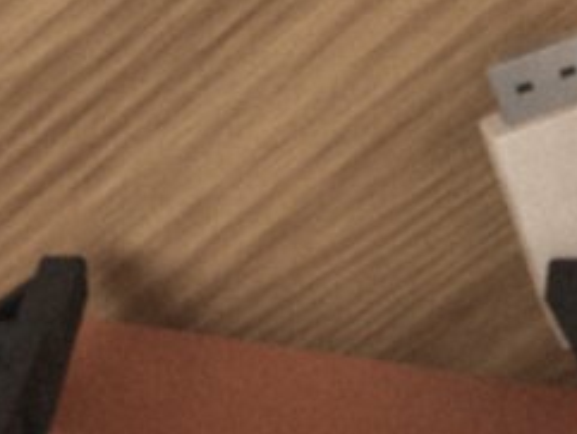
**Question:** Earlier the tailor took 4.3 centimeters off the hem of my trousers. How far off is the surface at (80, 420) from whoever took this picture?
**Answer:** Approximately 13.9 centimeters.

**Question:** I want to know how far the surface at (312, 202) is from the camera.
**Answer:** It's 15.7 centimeters away.

